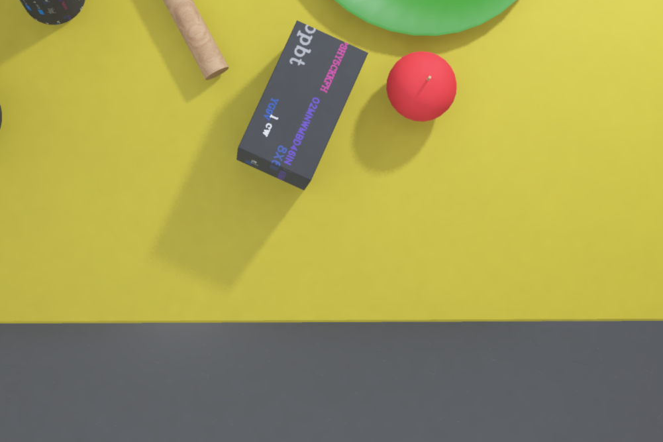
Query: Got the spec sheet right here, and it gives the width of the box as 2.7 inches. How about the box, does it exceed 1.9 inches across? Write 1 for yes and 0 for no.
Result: 1
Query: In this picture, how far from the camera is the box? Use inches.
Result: 36.5
